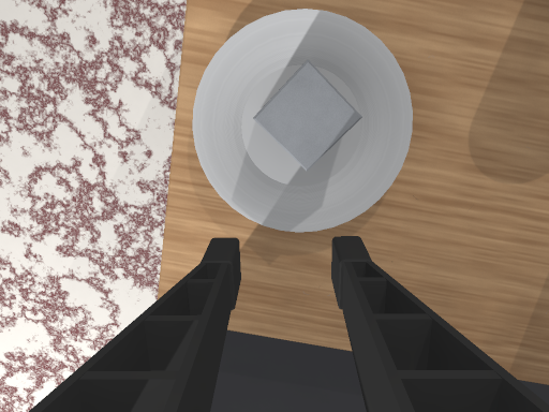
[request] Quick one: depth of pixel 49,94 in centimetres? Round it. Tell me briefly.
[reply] Maybe 124 centimetres.
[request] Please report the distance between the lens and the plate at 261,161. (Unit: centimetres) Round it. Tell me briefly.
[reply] Estimated at 34 centimetres.
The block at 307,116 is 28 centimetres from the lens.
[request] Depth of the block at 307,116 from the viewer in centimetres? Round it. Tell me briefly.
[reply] That's 28 centimetres.
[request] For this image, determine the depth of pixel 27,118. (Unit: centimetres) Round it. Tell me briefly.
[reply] 131 centimetres from the camera.
